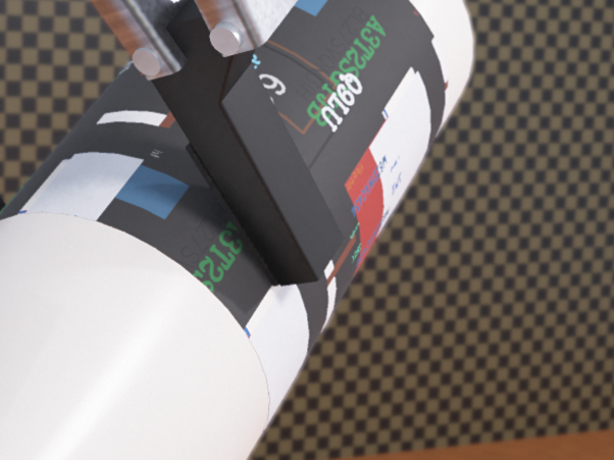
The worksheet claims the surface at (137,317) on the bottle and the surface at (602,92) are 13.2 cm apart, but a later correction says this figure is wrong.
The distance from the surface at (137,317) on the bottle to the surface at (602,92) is 348.2 cm.
